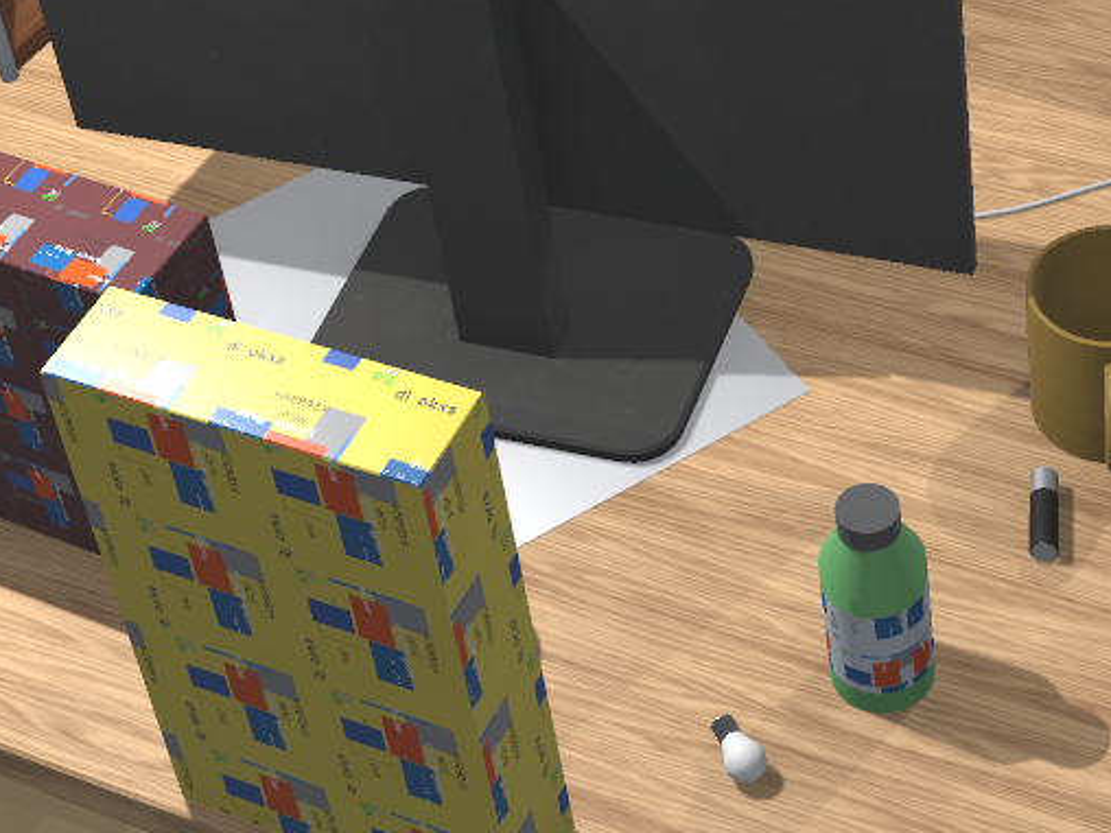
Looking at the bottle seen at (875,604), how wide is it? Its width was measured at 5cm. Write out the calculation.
True size = 5.0 cm (as stated)
There's nothing to calculate: the width is 5.0 cm.
